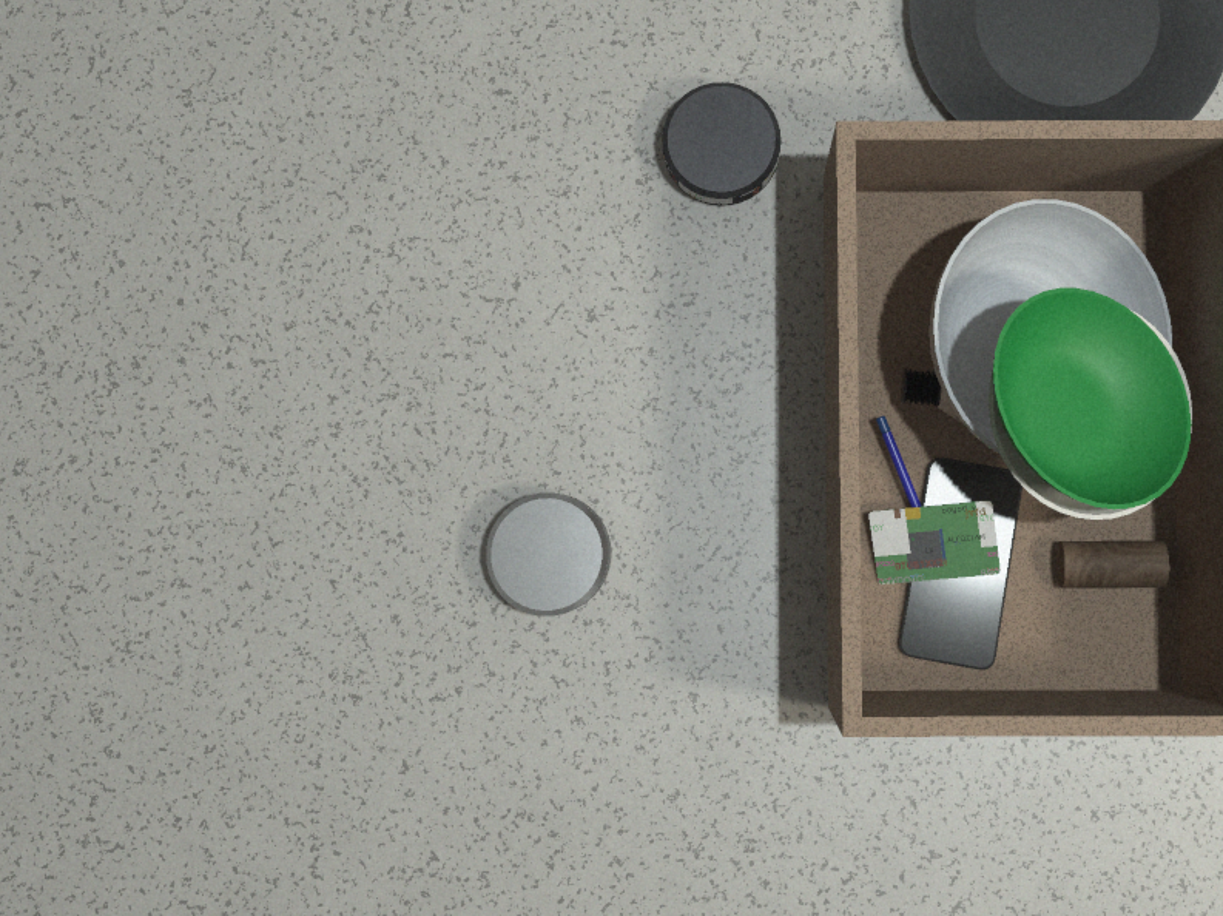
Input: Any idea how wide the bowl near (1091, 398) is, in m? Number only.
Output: 0.143
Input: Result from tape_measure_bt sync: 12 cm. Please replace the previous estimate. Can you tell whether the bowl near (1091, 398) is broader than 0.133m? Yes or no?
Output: no
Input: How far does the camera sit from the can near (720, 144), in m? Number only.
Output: 1.006
